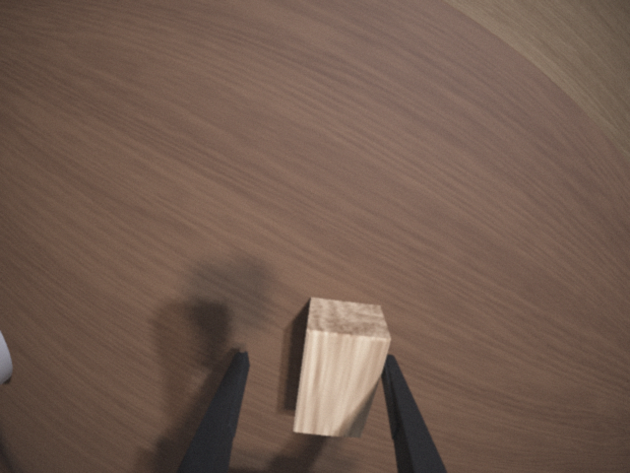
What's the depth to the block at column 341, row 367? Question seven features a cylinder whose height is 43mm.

Somewhere near 113mm.

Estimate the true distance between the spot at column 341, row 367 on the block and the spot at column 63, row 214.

Just about 157mm.

